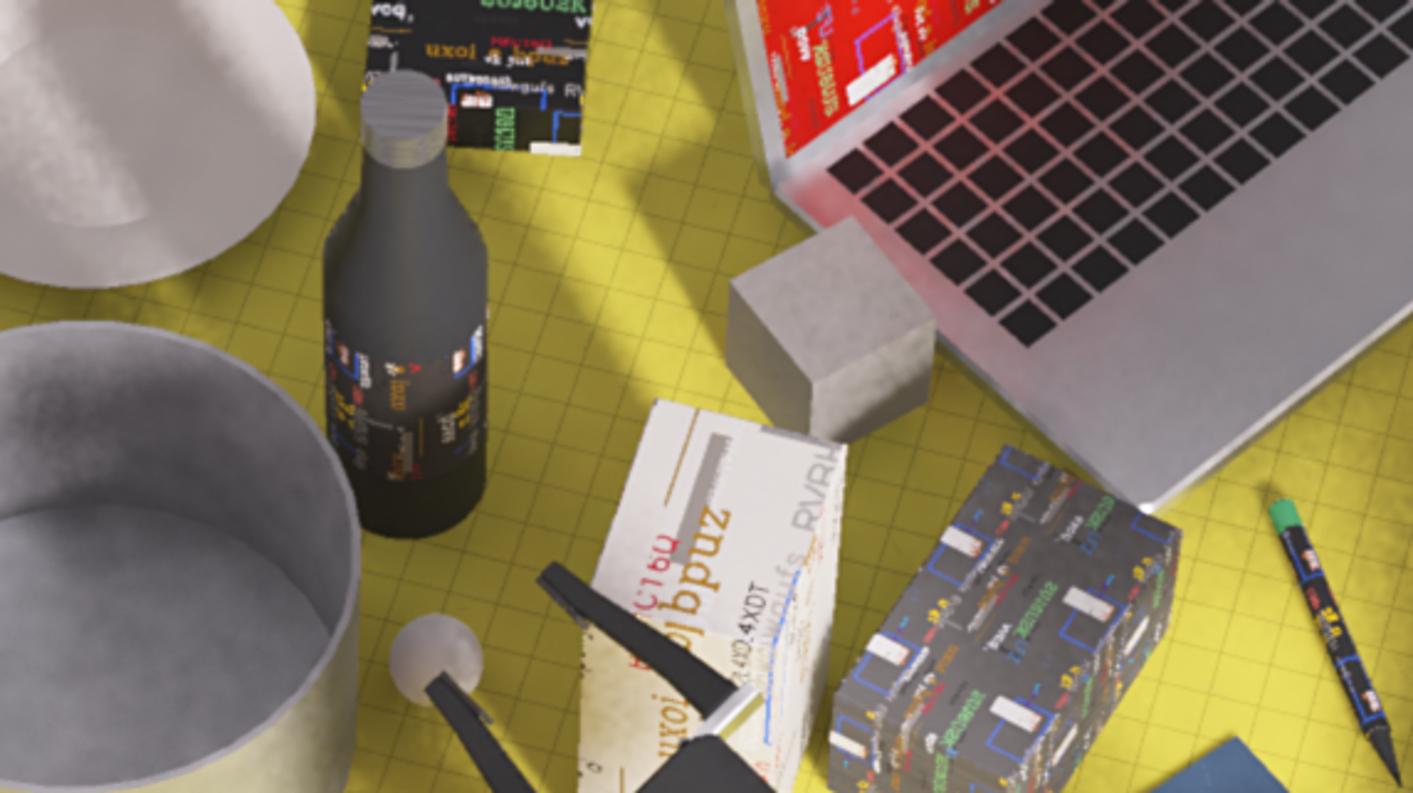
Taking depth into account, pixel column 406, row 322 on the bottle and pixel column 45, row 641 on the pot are 0.2 m apart.
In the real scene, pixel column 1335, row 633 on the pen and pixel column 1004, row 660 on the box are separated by 0.15 m, point to point.
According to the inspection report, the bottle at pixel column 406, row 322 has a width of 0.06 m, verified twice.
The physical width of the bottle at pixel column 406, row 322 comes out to 0.06 m.
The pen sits 2.77 m from the camera.
